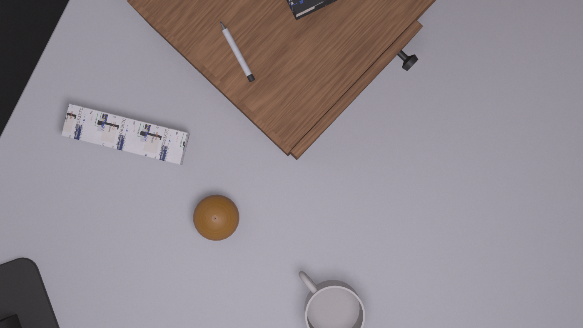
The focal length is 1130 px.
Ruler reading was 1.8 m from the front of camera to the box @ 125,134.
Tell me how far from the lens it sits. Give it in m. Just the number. 1.8
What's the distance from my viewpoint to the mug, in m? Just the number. 1.83
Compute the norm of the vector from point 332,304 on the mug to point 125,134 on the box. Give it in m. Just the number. 0.43
